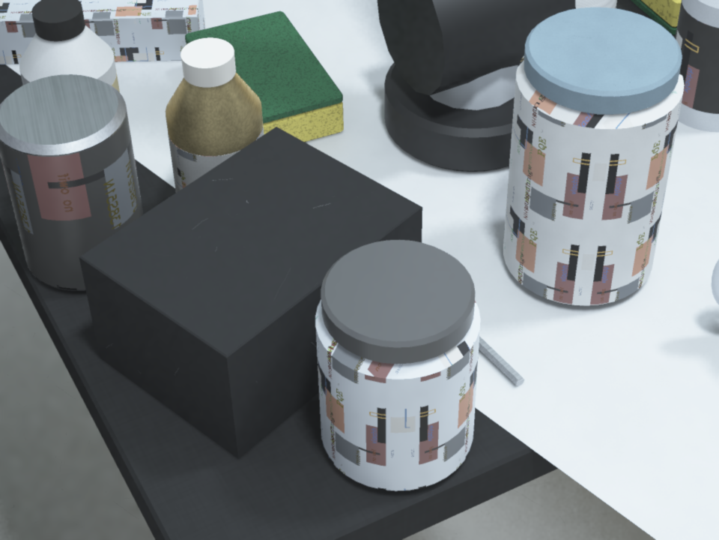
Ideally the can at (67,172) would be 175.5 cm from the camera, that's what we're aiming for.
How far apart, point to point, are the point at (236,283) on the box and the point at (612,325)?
22.7 cm
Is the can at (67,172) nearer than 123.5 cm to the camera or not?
yes
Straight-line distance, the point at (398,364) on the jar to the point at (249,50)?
37.3 cm
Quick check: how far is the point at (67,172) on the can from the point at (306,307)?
15.9 cm
